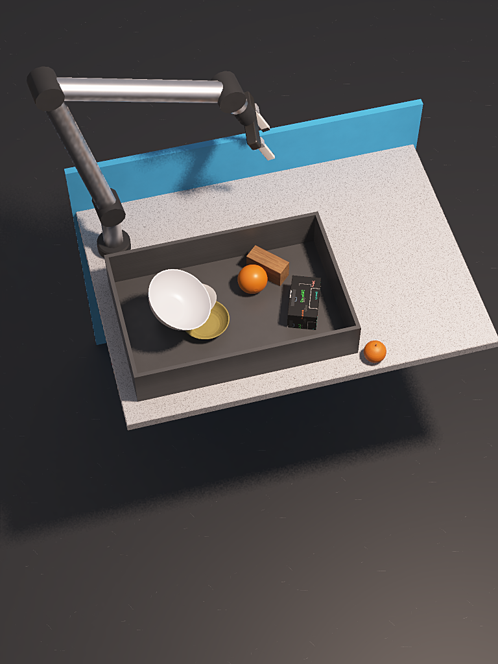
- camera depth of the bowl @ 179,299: 343 centimetres.
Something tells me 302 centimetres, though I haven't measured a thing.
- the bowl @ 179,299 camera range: 343 centimetres.
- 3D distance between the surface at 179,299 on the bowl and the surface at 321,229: 44 centimetres.
